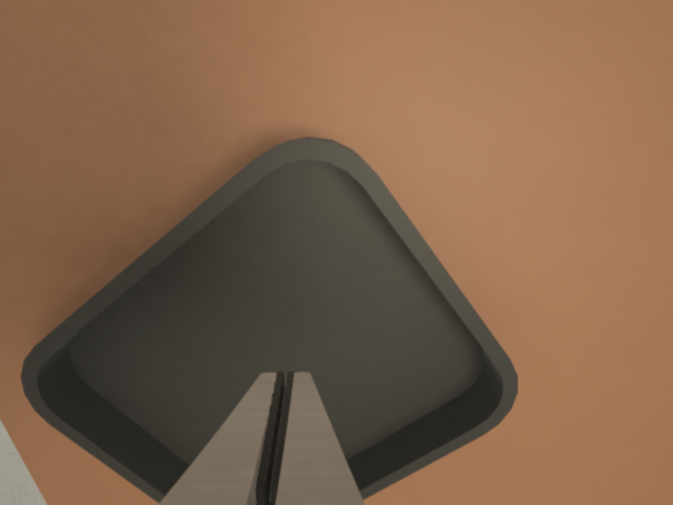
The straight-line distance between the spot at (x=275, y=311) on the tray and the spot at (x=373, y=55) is 12 cm.
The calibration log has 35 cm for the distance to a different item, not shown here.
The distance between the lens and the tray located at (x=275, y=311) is 17 cm.
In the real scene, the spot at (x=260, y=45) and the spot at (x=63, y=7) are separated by 7 cm, point to point.
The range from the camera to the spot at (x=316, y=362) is 18 cm.
